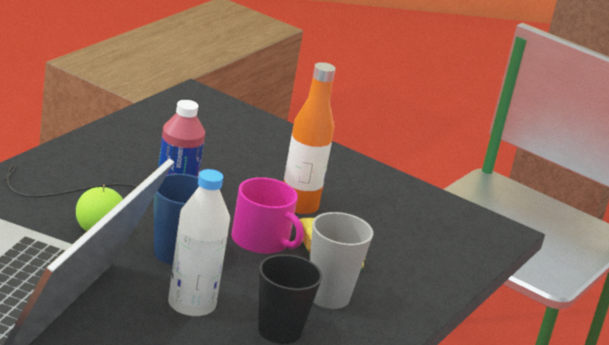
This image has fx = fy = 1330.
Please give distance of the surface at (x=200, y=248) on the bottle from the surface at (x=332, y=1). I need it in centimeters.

385 centimetres

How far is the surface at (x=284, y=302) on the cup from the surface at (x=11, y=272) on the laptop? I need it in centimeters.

36 centimetres

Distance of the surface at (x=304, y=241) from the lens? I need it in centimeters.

192 centimetres

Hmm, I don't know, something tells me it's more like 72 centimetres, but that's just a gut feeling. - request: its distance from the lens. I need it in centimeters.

192 centimetres

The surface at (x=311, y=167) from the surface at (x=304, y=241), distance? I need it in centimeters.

12 centimetres

